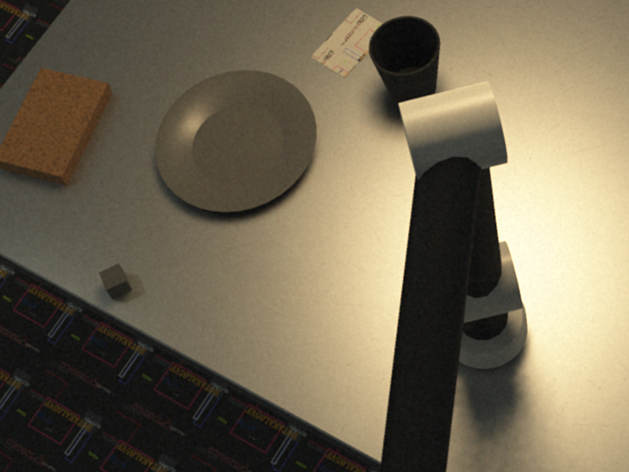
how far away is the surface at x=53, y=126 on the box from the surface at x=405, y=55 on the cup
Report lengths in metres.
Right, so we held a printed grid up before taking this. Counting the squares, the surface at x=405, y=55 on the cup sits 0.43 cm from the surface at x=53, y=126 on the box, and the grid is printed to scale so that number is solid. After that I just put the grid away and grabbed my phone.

Roughly 0.43 metres. The 0.43 cm figure must have the wrong number or unit.

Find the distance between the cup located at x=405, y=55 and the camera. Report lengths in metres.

About 1.66 metres from the camera.

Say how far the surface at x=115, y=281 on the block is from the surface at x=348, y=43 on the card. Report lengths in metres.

About 0.4 metres.

